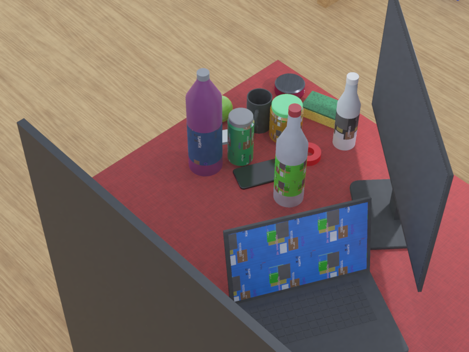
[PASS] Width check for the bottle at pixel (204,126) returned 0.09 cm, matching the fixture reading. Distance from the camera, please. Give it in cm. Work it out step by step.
0.09 cm can't be right, so I'll go by the picture.
Physical size ~ 8.7 cm
Endpoints: (186, 122), (222, 121)
Size in the image = sqrt((222 - 186)**2 + (122 - 121)**2) = 36 px
Focal length ~ 870 px
Depth = focal length * physical size / size in the image = 870 * 8.7 / 36 = 210.2 cm
